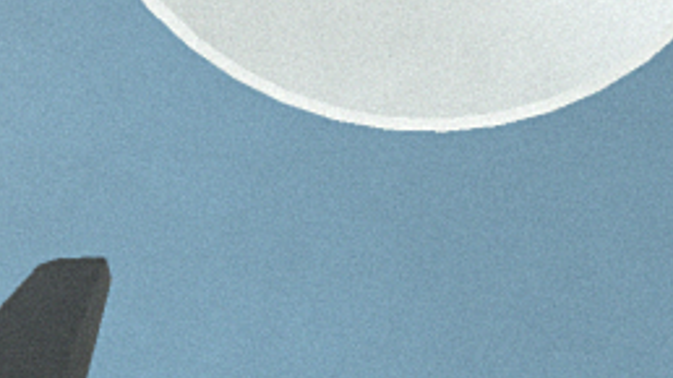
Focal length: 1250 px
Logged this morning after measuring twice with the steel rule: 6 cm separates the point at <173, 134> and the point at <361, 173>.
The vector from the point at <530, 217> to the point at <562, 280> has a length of 3 cm.
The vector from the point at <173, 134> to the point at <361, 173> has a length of 6 cm.
